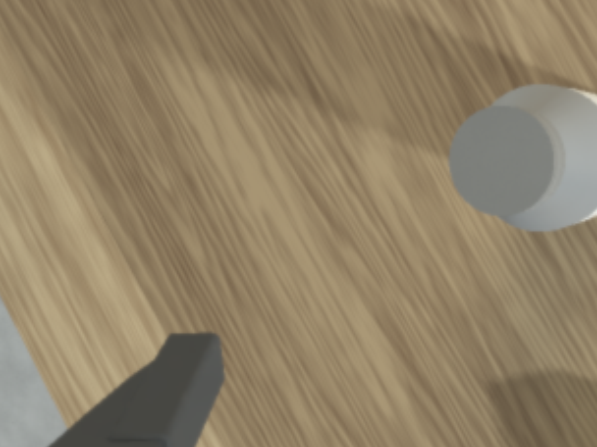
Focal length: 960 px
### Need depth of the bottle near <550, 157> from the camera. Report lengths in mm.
250

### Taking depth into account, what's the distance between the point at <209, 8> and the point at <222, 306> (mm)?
136

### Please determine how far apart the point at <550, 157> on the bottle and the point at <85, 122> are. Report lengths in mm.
295

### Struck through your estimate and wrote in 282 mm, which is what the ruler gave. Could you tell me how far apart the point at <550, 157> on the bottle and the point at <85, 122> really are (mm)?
282

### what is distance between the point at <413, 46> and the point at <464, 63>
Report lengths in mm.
23

